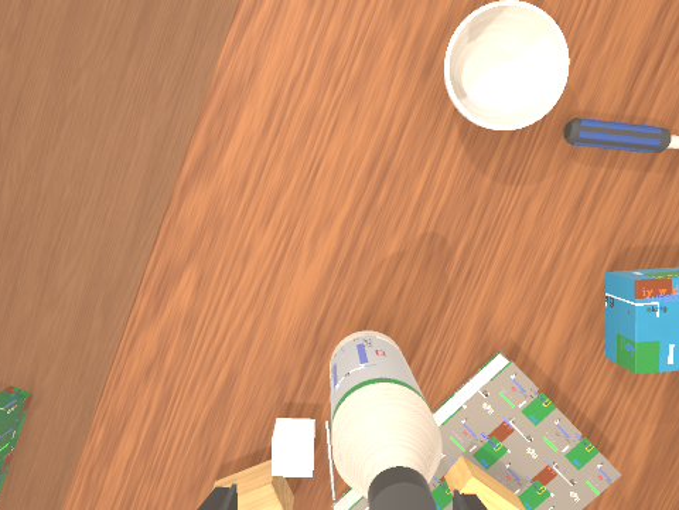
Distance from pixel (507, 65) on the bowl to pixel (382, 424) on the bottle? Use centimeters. Looks like 28.1 cm.
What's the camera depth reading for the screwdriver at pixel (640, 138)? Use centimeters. 36.4 cm.
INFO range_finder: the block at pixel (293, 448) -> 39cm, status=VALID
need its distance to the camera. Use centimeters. The depth is 39 cm.
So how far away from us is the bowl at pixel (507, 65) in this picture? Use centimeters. 38.7 cm from the camera.
